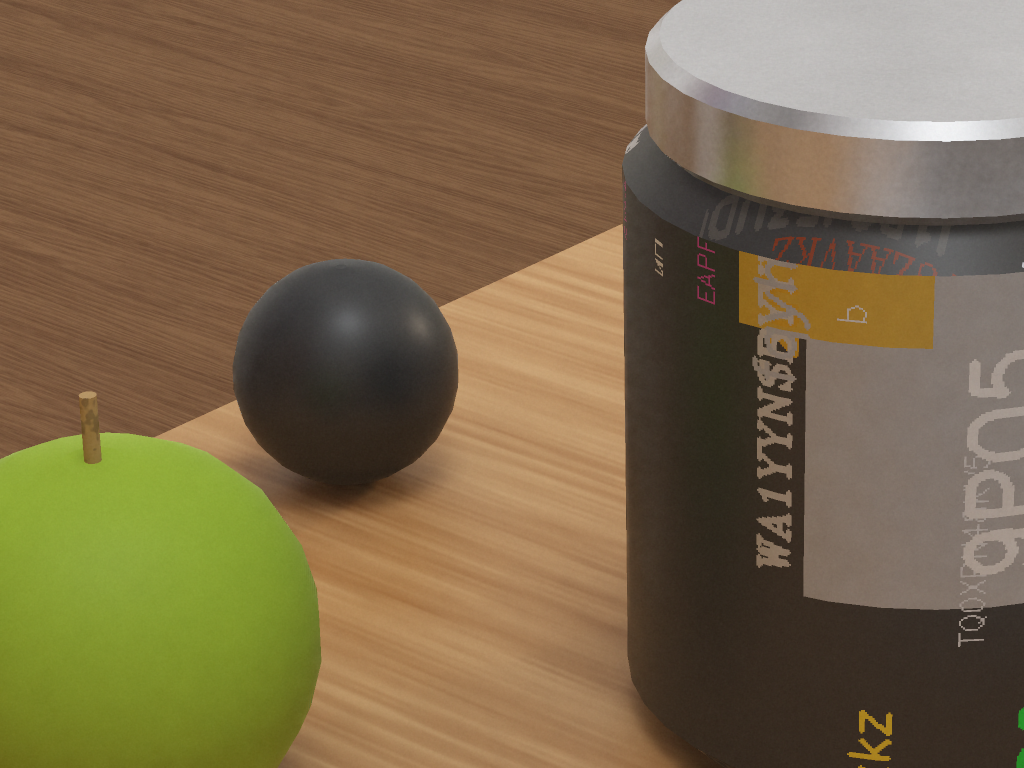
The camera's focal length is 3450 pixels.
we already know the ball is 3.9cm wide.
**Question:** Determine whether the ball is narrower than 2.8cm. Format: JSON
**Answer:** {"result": false}

